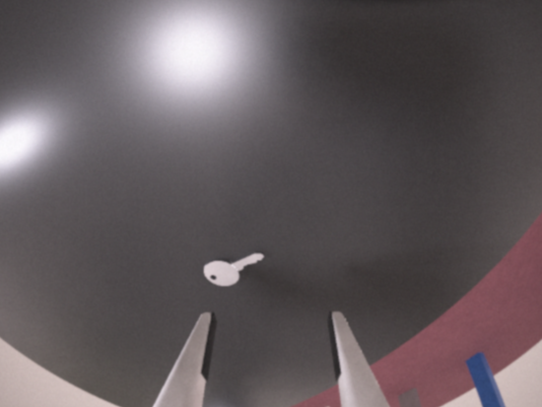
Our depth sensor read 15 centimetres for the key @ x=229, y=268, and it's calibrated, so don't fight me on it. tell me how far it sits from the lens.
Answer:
The stated value is 15 centimetres.
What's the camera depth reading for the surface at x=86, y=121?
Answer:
Depth: 11 centimetres.
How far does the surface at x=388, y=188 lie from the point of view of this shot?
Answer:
It's 12.3 centimetres away.
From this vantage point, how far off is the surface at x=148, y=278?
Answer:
It's 16.4 centimetres away.
